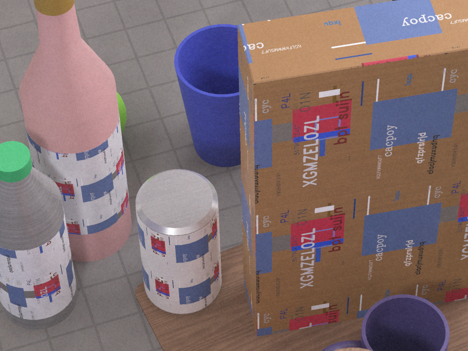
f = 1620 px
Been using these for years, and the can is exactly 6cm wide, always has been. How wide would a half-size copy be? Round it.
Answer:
3cm
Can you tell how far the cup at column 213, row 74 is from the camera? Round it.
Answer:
134cm
